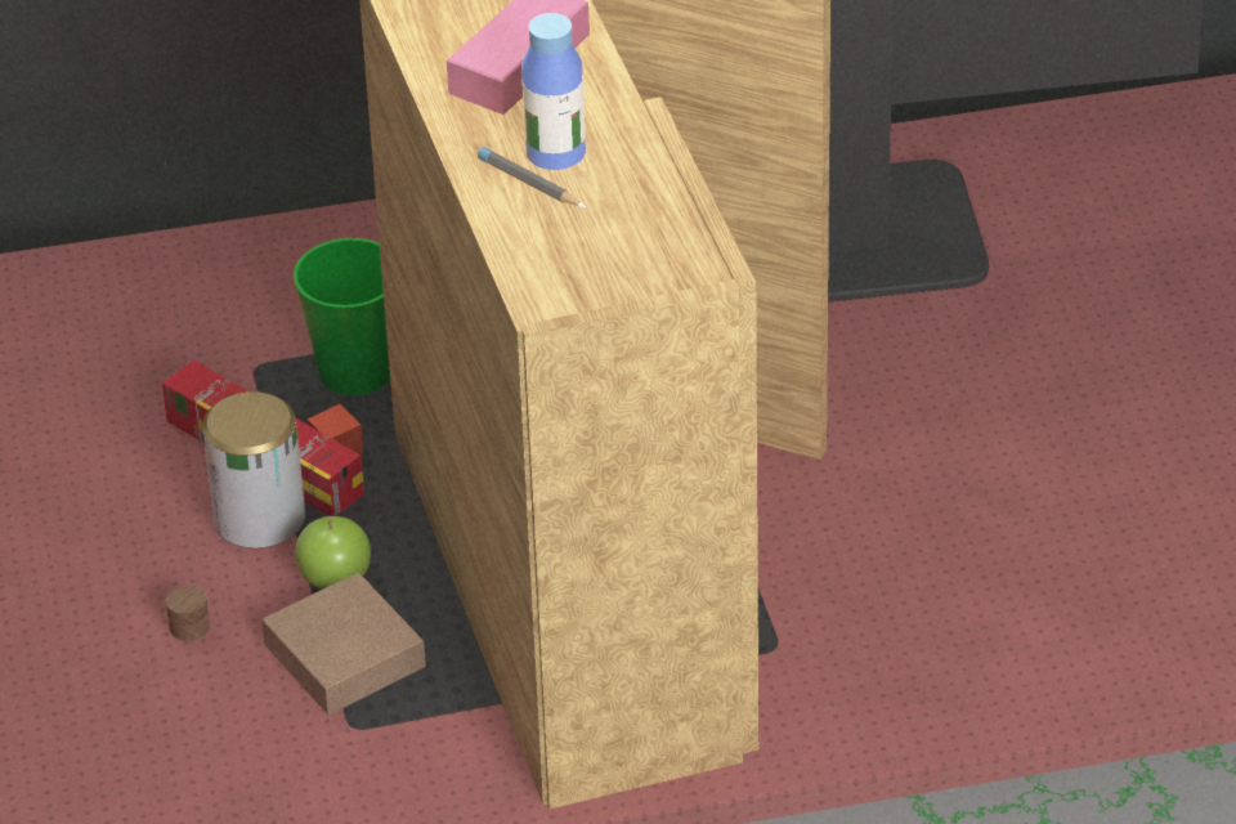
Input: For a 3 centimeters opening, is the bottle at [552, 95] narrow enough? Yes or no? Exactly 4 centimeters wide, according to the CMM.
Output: No
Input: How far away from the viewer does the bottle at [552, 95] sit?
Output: It's 289 centimeters away.
